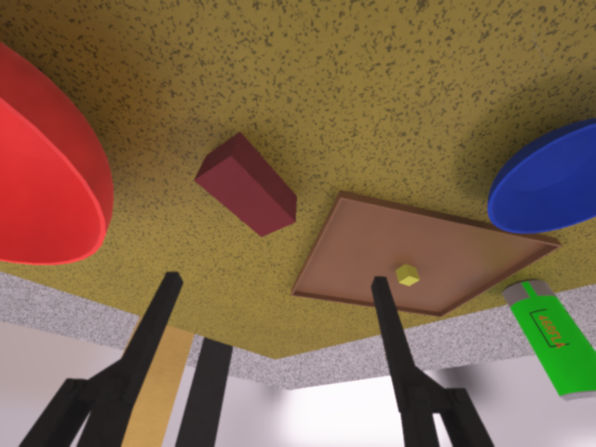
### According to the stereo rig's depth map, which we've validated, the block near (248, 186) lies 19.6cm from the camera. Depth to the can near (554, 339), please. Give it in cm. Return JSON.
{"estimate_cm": 29.7}

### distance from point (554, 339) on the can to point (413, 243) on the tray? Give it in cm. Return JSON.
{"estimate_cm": 20.1}

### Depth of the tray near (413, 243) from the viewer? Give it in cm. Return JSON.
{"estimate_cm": 29.2}

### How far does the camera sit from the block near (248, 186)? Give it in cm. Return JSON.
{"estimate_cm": 19.6}

